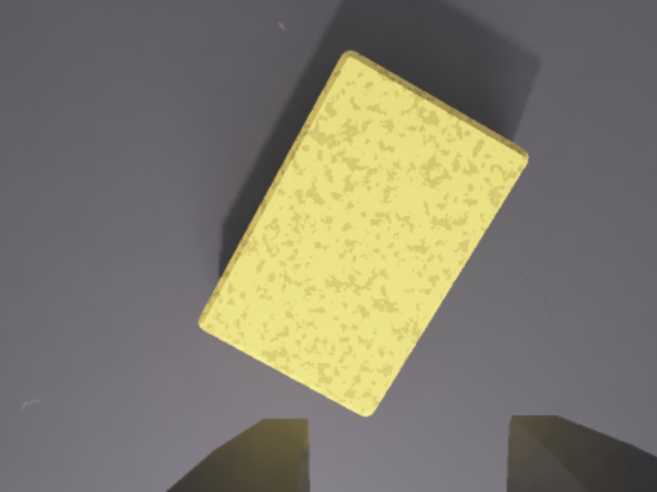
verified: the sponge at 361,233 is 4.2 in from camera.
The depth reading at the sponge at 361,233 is 4.2 in.
